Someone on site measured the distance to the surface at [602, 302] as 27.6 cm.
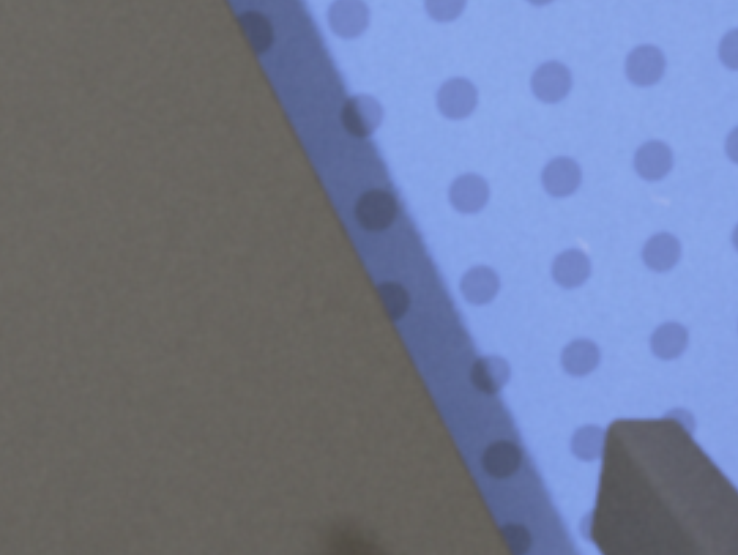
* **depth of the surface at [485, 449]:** 27.7 cm
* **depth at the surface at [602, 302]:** 27.6 cm
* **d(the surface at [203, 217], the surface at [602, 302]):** 11.7 cm
